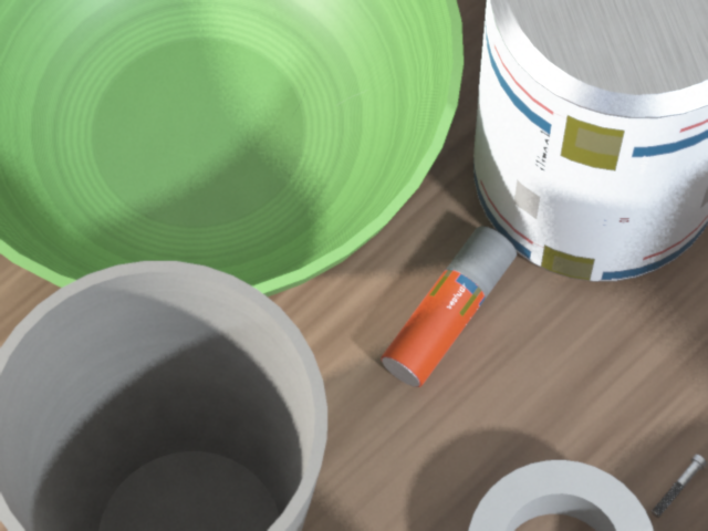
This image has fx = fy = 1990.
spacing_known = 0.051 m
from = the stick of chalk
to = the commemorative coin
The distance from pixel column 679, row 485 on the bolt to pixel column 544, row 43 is 0.14 m.
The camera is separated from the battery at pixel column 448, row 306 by 0.569 m.
